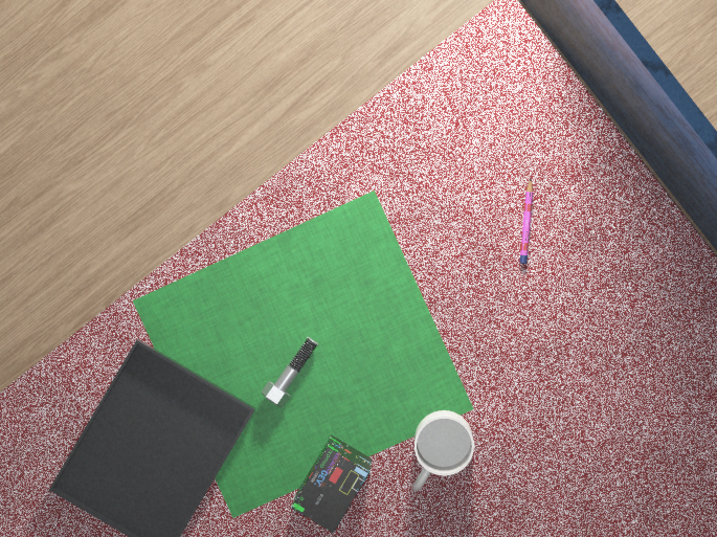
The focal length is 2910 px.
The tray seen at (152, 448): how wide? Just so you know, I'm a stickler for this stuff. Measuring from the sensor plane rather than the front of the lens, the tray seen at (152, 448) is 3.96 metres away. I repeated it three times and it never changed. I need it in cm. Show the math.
Distance from the camera ≈ 396.0 cm (given)
Edges: (93, 414), (211, 483)
Apparent size = √((211 - 93)² + (483 - 414)²) = 137 px
Physical size = distance from the camera × apparent size / focal length = 396.0 × 137 / 2910 = 18.6 cm
